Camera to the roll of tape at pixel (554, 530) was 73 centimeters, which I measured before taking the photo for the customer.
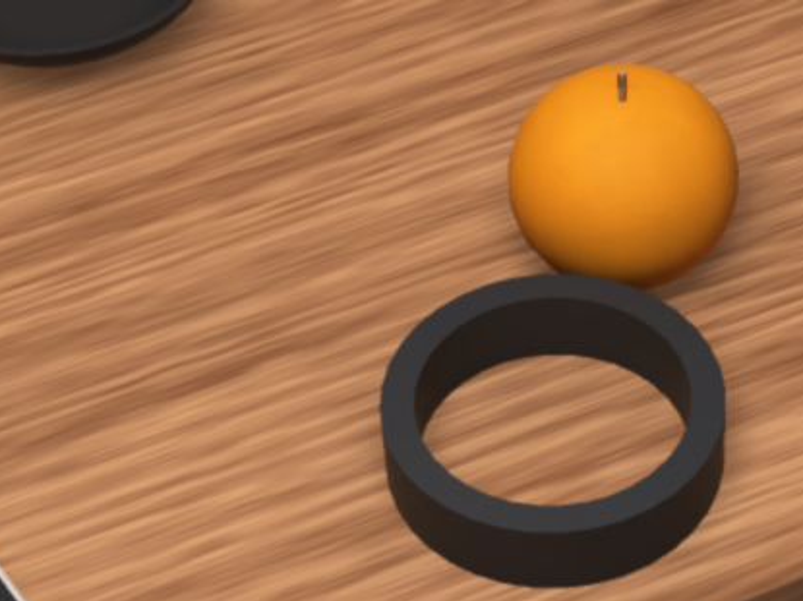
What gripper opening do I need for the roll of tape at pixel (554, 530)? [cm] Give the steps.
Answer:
Depth = 73.0 cm, as given
Opposite edges: (382, 431), (724, 431)
Size in pixels = 724 - 382 = 342 px
Focal length ~ 2940 px
Real size = depth * size in pixels / focal length = 73.0 * 342 / 2940 = 8.5 cm
